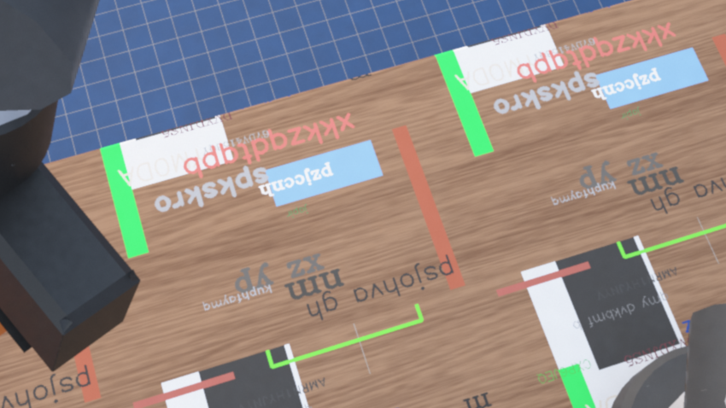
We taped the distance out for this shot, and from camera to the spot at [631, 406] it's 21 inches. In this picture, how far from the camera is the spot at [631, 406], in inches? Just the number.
21
